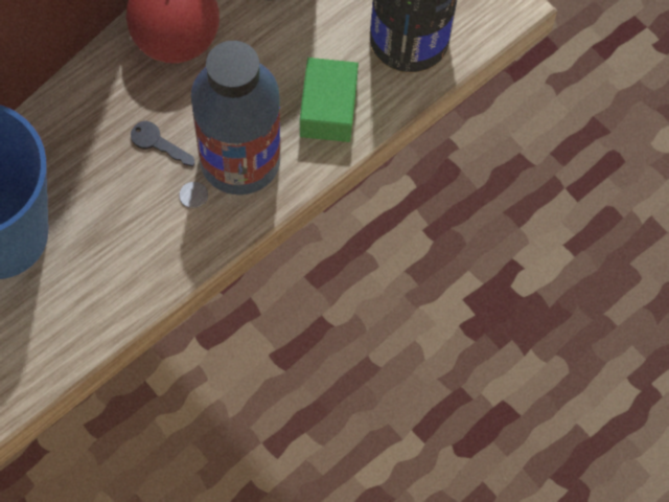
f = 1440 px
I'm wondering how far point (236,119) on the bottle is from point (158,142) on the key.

10.8 cm.

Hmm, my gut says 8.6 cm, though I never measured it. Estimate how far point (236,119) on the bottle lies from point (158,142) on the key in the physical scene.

10.8 cm.

